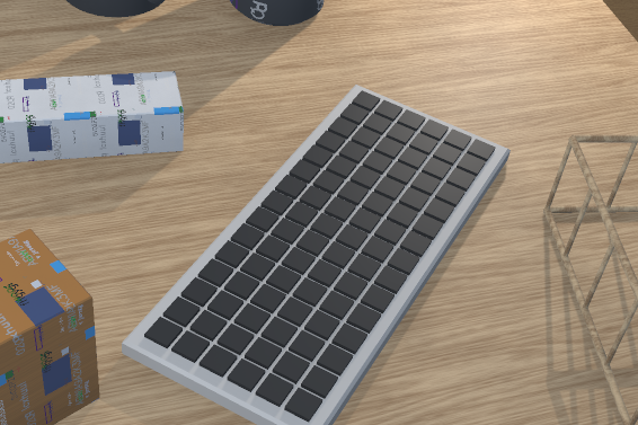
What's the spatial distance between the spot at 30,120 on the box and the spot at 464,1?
412 mm
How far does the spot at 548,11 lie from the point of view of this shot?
950 mm
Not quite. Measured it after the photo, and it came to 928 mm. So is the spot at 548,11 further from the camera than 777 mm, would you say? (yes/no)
yes
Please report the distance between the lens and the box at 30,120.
704 mm
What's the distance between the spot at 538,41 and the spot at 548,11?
48 mm
